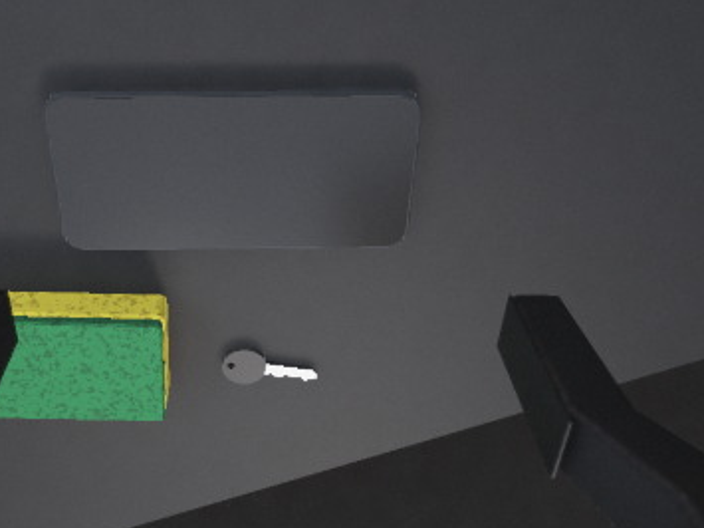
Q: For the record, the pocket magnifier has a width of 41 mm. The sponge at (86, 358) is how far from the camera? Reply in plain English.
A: Looks like 322 mm.
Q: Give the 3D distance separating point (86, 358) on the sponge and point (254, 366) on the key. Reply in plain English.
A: Just about 84 mm.
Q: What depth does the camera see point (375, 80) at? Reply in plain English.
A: Around 293 mm.
